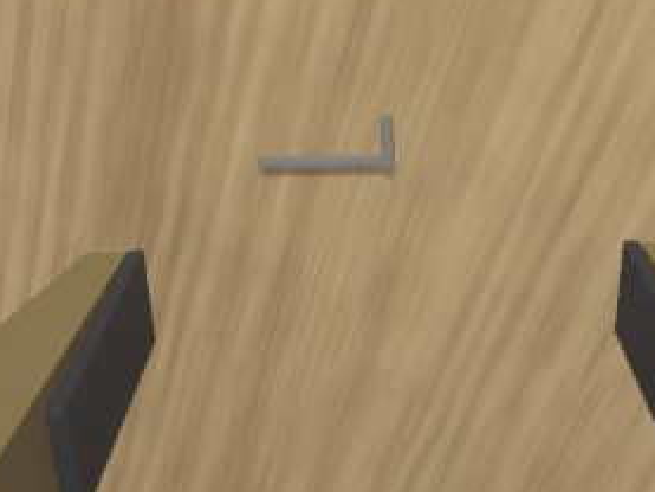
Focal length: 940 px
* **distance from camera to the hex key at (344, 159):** 26.8 centimetres
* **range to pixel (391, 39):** 25 centimetres
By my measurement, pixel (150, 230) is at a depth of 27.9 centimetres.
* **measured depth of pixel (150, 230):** 27.9 centimetres
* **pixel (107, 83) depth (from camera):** 25.6 centimetres
